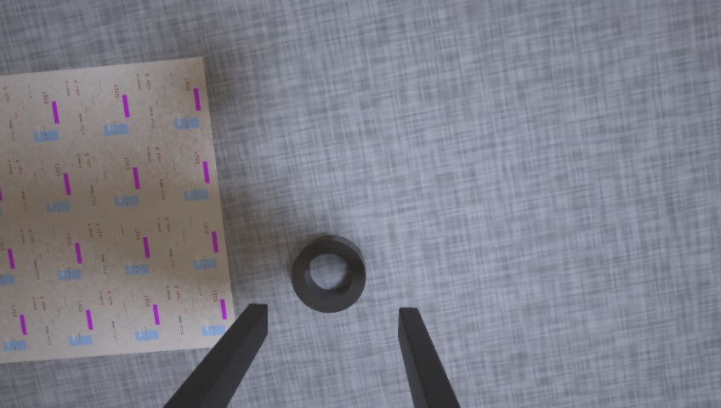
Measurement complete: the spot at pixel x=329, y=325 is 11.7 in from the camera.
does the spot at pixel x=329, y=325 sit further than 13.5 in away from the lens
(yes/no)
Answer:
no
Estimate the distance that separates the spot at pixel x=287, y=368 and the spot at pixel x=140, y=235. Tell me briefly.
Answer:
Straight line: 7.1 in.
